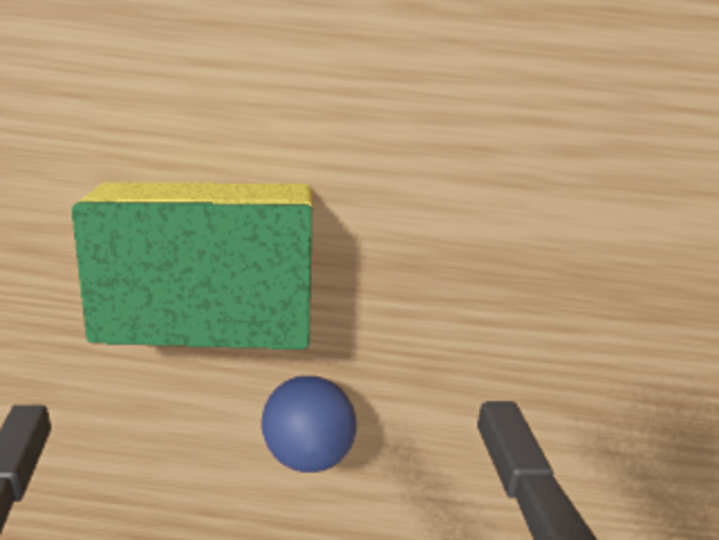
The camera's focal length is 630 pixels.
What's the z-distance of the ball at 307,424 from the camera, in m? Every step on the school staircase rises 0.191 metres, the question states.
0.26
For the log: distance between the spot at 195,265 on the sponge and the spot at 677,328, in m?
0.213
